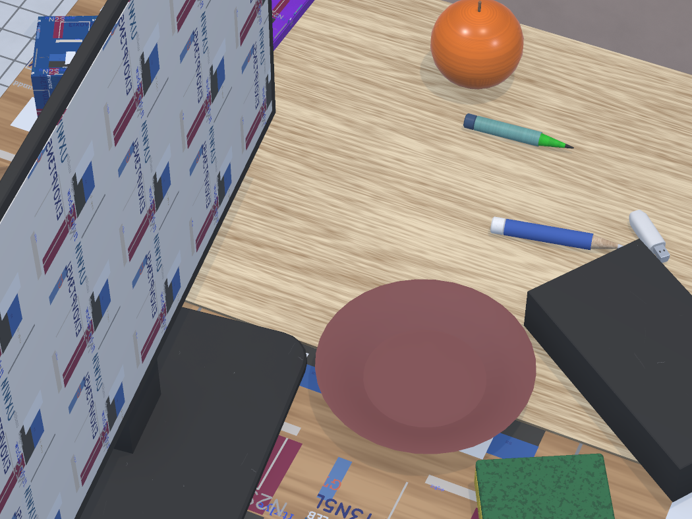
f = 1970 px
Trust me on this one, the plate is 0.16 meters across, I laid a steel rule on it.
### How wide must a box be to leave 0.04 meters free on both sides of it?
0.24 meters.

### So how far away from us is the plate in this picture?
1.45 meters.

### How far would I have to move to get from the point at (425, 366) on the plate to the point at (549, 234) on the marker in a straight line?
0.16 meters.

